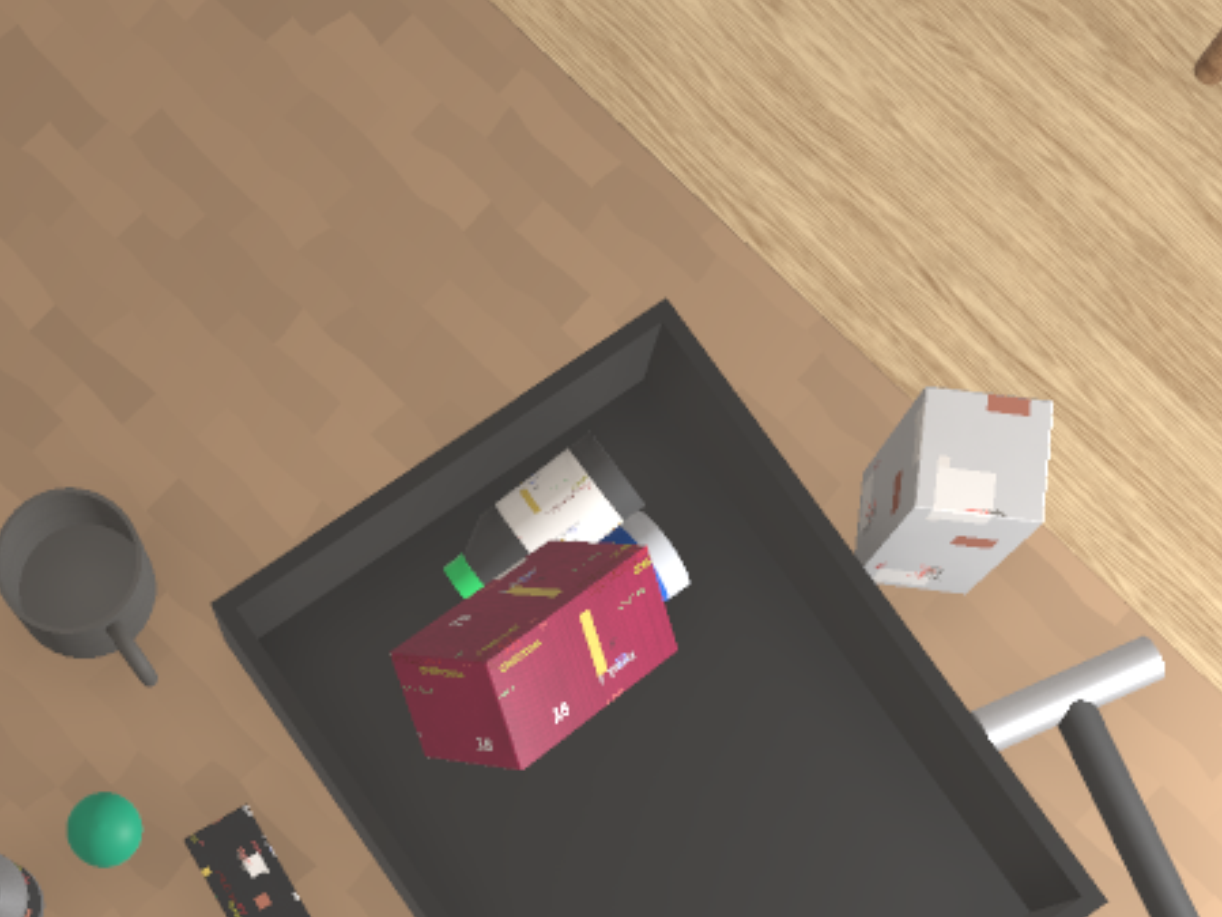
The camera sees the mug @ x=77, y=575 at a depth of 155cm.
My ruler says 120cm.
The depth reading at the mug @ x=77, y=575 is 120cm.
